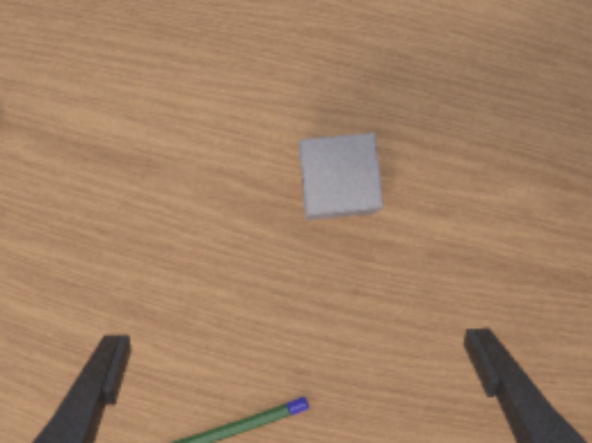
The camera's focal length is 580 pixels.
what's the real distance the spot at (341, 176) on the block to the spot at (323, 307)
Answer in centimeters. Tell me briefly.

Just about 7.9 cm.

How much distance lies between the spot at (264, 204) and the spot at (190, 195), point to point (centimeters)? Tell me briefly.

roughly 4.3 cm

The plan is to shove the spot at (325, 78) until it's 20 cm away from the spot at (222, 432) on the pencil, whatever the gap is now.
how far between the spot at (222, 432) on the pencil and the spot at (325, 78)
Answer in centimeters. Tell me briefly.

Looks like 21.4 cm.

